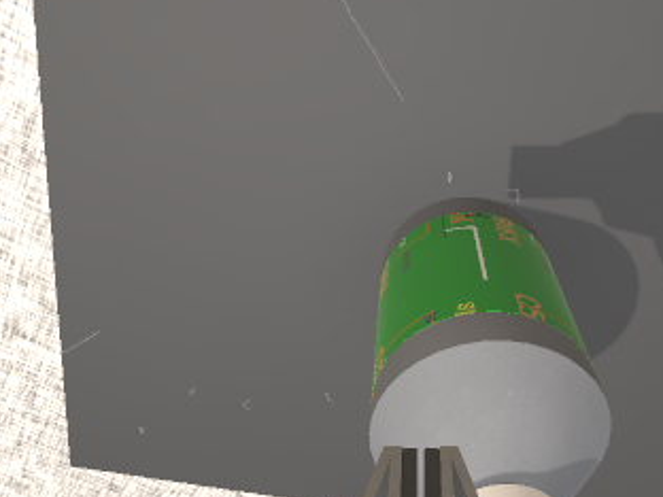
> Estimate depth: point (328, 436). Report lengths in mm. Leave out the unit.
313
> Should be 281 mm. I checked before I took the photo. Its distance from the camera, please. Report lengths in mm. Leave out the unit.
281
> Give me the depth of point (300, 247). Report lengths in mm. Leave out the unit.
239
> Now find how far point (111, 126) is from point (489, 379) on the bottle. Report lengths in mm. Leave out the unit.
156
